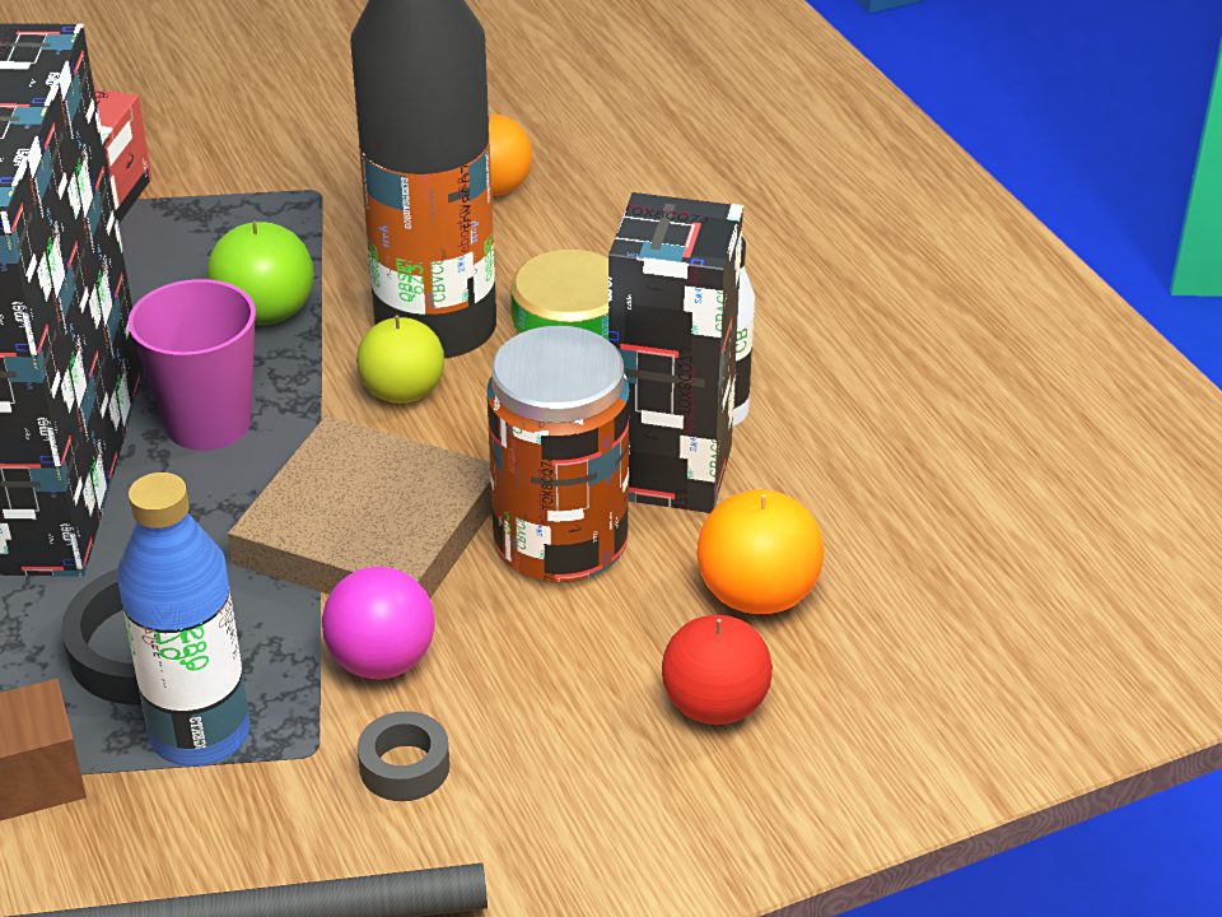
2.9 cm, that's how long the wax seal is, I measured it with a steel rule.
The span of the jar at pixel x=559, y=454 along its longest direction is 16 cm.
